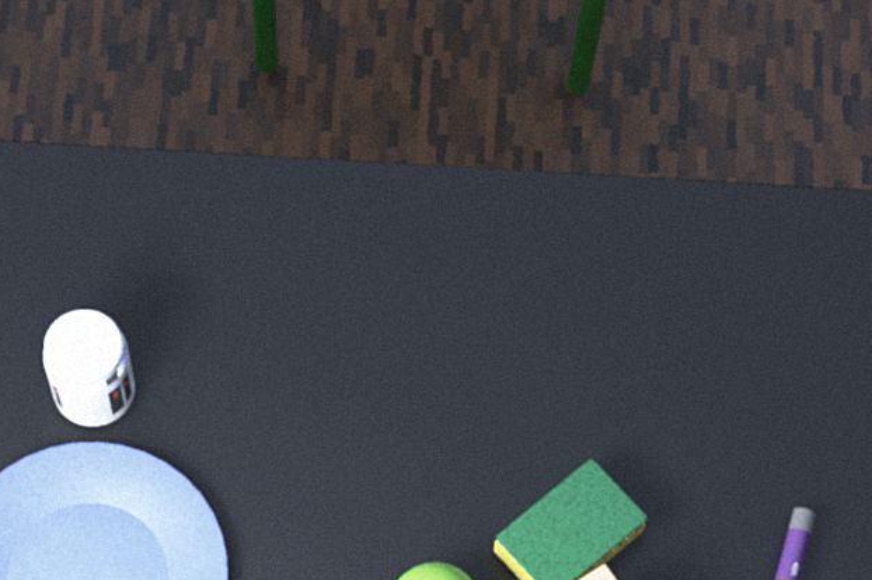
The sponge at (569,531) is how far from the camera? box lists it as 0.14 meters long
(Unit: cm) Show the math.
Actual span = 14.0 cm, as given
Opposite edges: (517, 576), (621, 490)
Span in the image = sqrt((621 - 517)^2 + (576 - 490)^2) = 135 px
Focal length ≈ 2390 px
Depth = focal length * actual span / span in the image = 2390 * 14.0 / 135 = 247.9 cm
